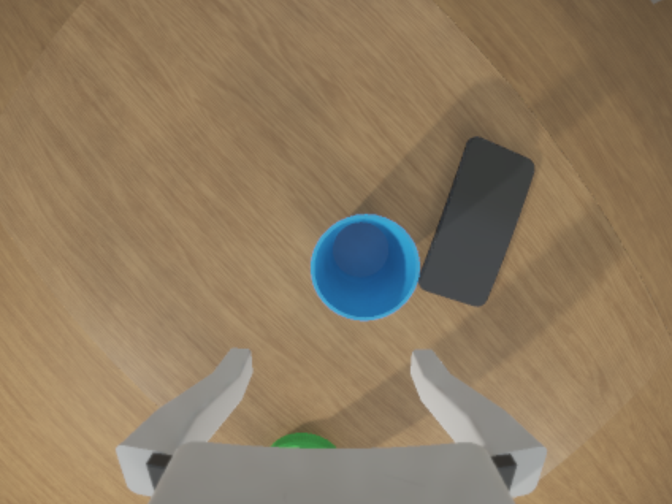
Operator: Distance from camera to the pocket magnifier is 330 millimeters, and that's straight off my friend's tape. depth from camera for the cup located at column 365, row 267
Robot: 394 millimeters
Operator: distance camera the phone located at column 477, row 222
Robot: 379 millimeters
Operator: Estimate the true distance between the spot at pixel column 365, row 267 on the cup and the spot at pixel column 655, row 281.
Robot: 1369 millimeters
